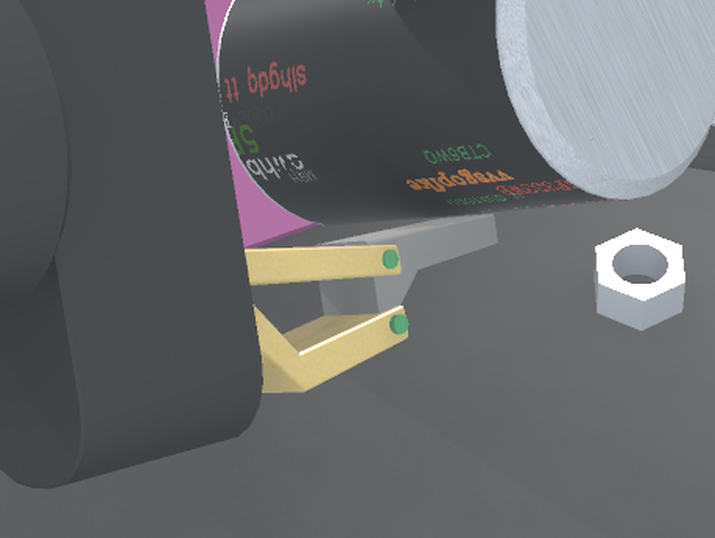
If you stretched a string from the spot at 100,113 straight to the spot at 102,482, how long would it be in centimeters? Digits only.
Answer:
20.4
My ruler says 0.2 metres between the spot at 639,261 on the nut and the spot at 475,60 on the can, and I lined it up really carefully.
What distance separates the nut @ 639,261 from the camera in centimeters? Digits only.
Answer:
66
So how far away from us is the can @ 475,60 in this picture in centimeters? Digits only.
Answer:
47.4
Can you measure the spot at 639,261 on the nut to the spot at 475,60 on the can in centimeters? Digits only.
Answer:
20
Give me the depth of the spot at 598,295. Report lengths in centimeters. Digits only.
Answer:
64.8
